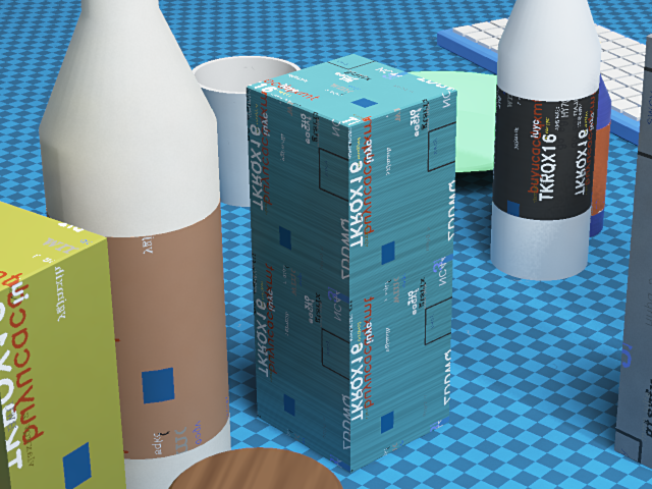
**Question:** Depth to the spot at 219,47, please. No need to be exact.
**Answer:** Its depth is about 1.37 m.

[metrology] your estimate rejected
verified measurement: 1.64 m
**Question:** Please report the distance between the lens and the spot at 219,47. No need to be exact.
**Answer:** Depth: 1.64 m.

